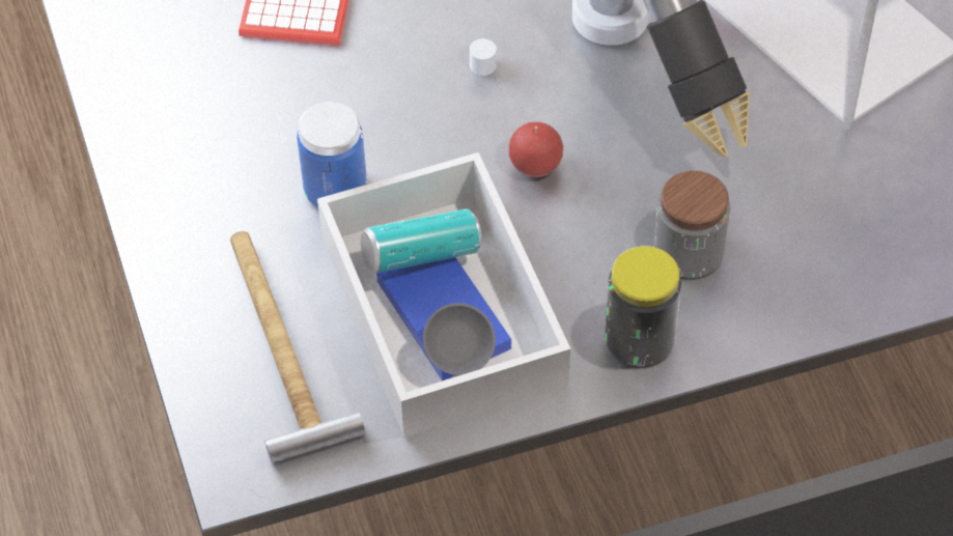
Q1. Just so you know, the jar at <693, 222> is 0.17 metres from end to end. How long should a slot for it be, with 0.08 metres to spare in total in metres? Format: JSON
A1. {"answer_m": 0.25}

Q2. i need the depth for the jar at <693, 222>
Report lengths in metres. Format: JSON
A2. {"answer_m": 3.35}

